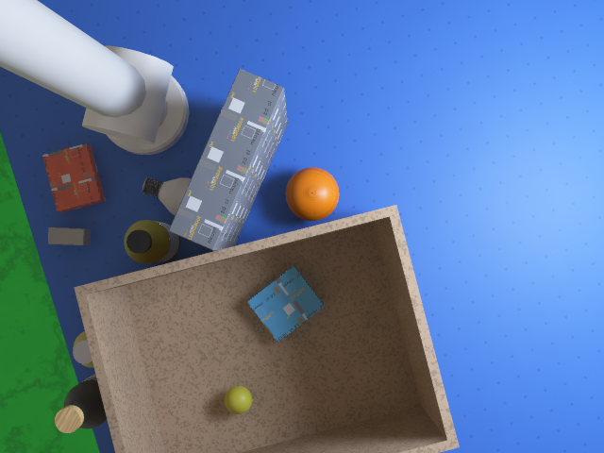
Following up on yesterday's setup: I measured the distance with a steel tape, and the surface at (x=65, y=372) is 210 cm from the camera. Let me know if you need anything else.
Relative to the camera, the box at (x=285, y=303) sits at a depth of 117 cm.
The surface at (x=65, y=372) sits 210 cm from the camera.
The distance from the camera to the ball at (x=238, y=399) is 116 cm.
